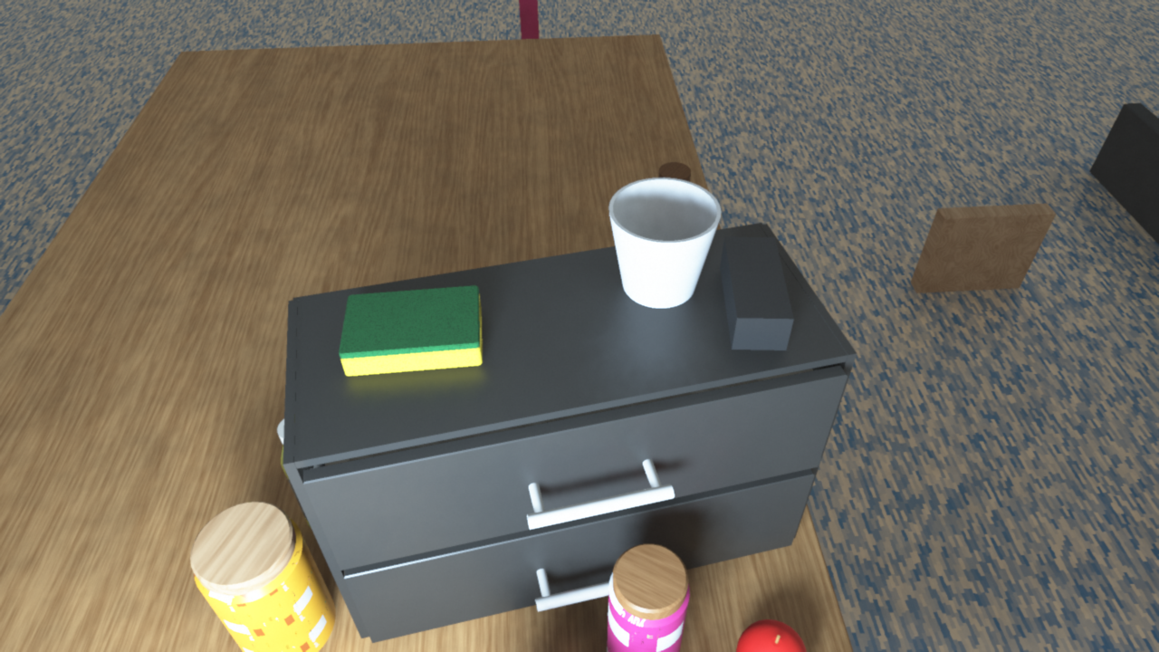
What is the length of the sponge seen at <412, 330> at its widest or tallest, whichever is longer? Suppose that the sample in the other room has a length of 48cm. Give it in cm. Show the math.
Depth ≈ 60.1 cm
Edges: (341, 336), (481, 325)
Apparent size = √((481 - 341)² + (336 - 325)²) = 140 px
Focal length ≈ 790 px
Real size = depth × apparent size / focal length = 60.1 × 140 / 790 = 10.7 cm
